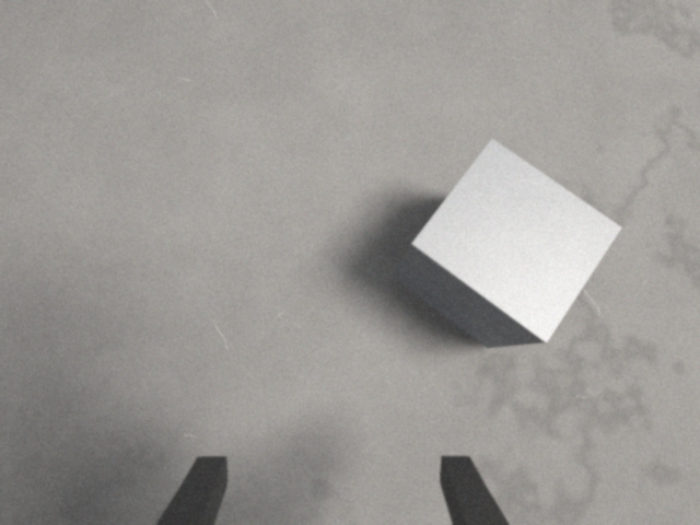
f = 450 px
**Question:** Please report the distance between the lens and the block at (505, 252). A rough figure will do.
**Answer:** about 14 cm

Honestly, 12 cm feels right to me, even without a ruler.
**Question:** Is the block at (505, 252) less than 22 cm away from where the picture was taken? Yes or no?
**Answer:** yes

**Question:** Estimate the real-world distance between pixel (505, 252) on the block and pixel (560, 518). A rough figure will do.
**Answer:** about 11 cm

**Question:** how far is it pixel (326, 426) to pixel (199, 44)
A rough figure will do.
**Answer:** about 18 cm

